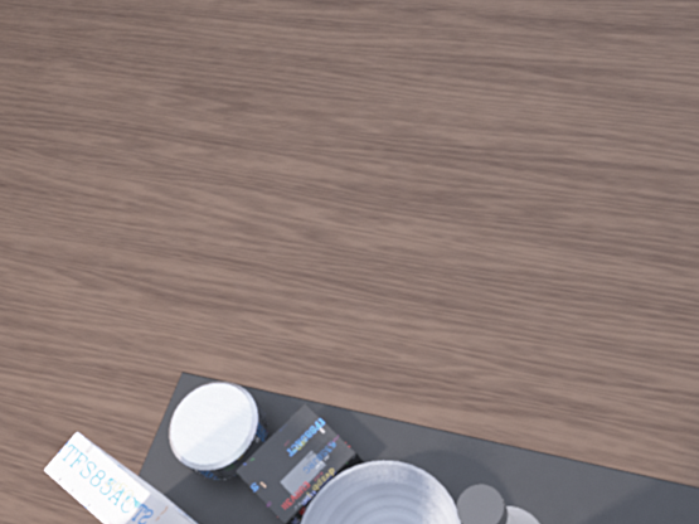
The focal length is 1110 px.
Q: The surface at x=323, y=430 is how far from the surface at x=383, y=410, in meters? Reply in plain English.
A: Looks like 1.053 m.
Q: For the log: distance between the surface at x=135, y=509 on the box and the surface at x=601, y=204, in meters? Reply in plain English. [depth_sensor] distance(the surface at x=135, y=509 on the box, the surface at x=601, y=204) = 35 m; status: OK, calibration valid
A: I think there's been a mix-up: it looks like 1.447 m, not 35 m.
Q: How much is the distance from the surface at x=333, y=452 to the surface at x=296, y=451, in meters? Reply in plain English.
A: Approximately 0.034 m.
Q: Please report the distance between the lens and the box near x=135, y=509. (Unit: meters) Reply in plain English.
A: It's about 0.834 m away.
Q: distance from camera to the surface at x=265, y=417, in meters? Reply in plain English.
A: It's 1.016 m away.
